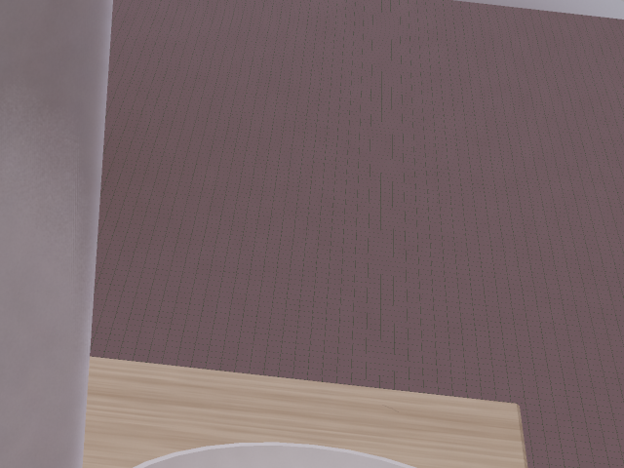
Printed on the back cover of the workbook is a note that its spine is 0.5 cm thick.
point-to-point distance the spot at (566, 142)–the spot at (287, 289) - 107.3 cm
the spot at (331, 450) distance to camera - 92.7 cm
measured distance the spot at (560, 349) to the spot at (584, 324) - 12.4 cm
